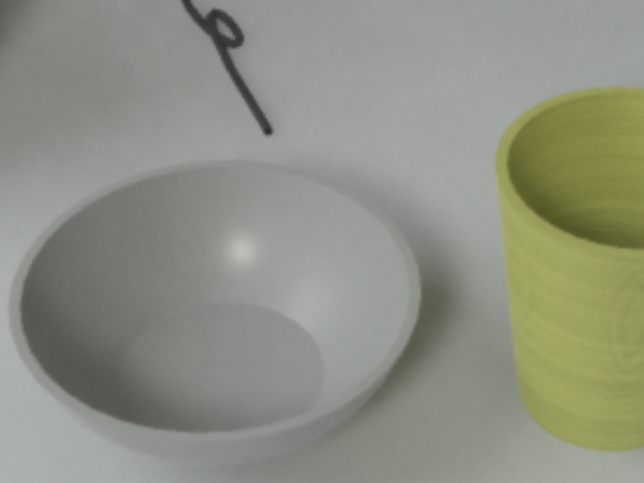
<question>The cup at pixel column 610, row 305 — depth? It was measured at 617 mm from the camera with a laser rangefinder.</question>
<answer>617 mm</answer>
